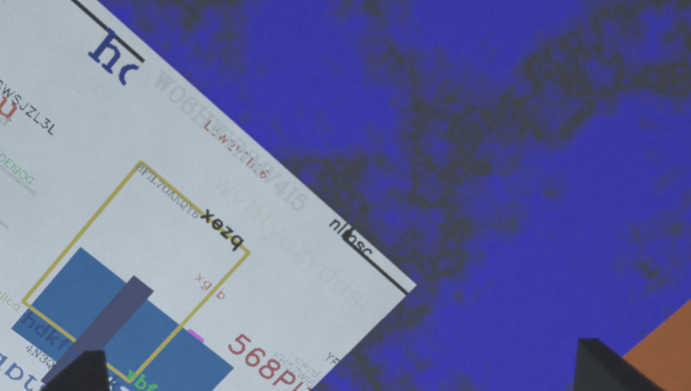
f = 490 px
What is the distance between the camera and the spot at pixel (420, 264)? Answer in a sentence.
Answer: It's 16.9 cm away.
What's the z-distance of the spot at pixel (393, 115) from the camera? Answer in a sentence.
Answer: It's 15.9 cm away.
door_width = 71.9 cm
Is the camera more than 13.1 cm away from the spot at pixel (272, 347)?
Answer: yep
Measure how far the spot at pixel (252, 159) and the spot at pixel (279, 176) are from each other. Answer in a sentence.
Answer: My estimate is 1.1 cm.
